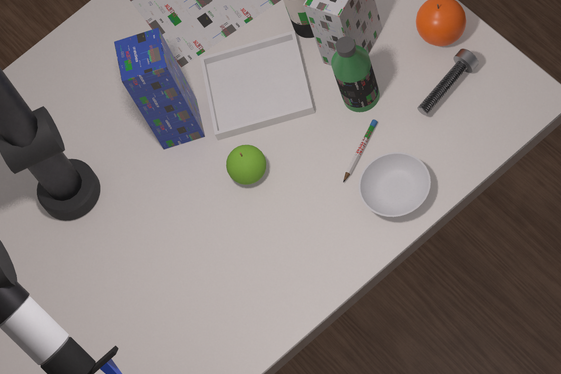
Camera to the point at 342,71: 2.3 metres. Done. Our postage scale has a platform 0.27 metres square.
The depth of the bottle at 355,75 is 2.3 metres.
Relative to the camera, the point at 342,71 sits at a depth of 2.3 metres.
